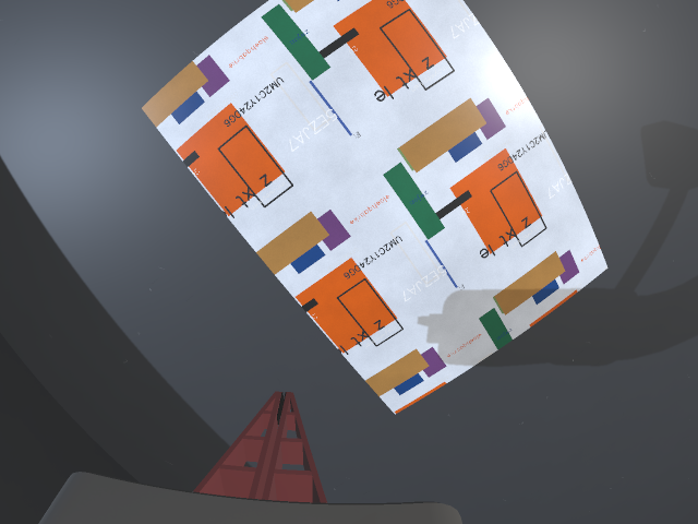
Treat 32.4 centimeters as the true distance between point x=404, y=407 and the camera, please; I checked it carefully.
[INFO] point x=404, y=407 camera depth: 32.4 centimeters
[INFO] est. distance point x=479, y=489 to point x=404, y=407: 15 centimeters
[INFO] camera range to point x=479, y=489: 36.7 centimeters
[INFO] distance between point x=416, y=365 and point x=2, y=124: 38 centimeters
